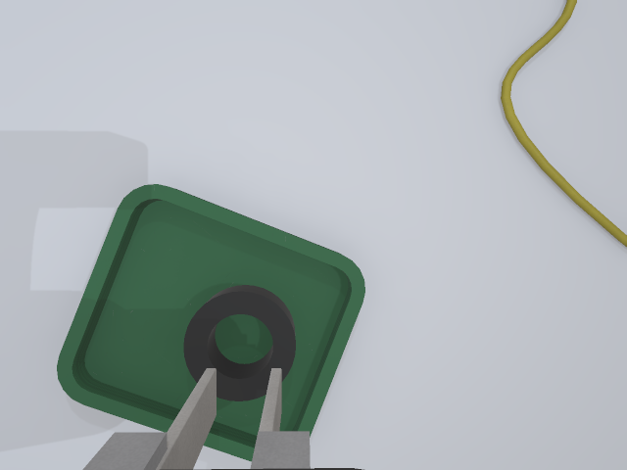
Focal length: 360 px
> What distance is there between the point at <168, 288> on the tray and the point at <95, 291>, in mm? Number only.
33
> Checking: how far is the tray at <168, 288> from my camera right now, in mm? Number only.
191
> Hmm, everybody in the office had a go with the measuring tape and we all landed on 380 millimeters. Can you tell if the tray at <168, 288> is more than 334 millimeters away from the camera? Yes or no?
yes
